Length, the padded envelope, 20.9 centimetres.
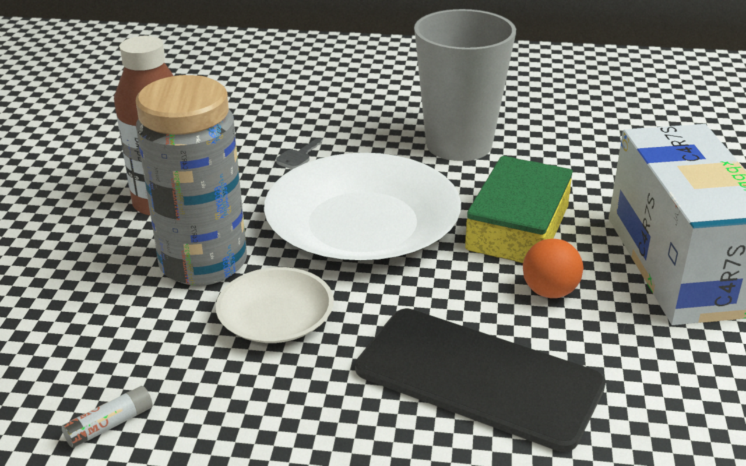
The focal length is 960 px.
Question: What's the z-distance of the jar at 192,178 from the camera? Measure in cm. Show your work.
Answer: Real span ≈ 14.1 cm
Edge pixels: (177, 76), (211, 283)
Span in the image = √((211 - 177)² + (283 - 76)²) = 210 px
Depth = focal length · real span / span in the image = 960 · 14.1 / 210 = 64.5 cm
